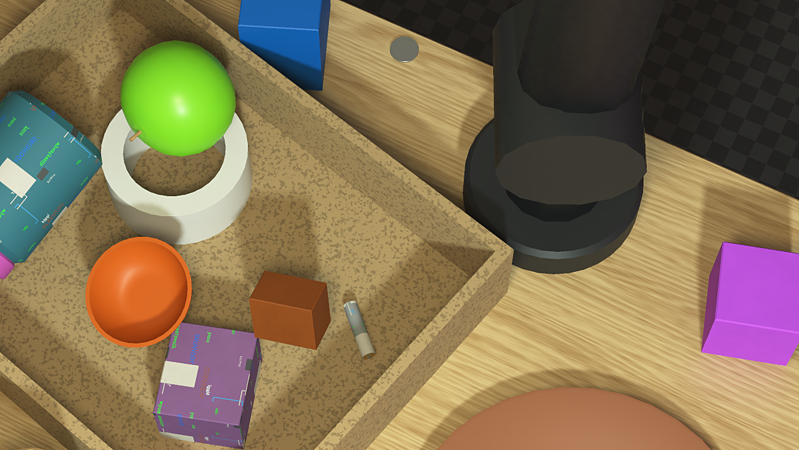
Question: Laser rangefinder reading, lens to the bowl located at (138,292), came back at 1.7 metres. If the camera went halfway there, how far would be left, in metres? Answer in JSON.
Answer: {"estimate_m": 0.85}

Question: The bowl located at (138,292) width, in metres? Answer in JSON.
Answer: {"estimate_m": 0.1}

